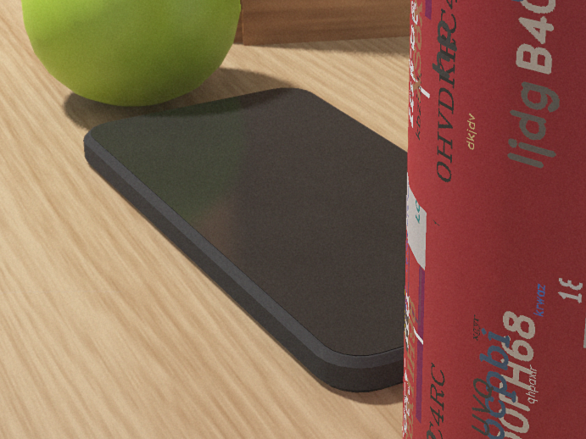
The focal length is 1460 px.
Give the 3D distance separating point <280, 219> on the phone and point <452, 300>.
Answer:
Just about 134 mm.
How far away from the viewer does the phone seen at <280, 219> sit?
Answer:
The phone seen at <280, 219> sits about 340 mm away.
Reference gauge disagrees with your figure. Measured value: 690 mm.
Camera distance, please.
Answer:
I'll go with the given 690 mm.
